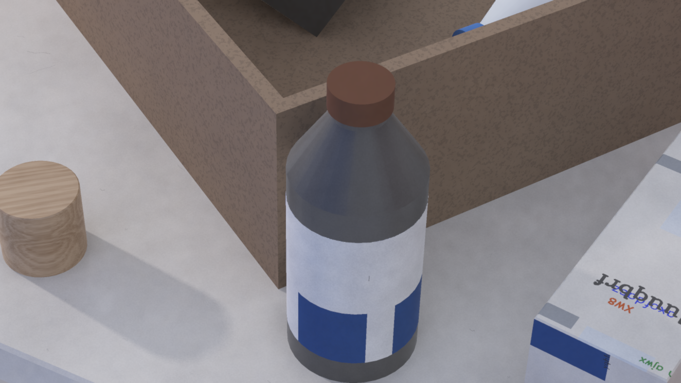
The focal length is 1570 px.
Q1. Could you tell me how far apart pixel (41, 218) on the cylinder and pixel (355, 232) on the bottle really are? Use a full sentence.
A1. Between pixel (41, 218) on the cylinder and pixel (355, 232) on the bottle, the distance is 18.2 centimetres.

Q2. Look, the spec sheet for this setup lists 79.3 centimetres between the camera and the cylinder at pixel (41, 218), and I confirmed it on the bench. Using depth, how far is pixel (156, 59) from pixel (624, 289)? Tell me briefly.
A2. Straight-line distance, pixel (156, 59) to pixel (624, 289): 29.6 centimetres.

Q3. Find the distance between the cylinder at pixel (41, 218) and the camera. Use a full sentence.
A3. Along the camera's viewing axis, the cylinder at pixel (41, 218) is 79.3 centimetres out.

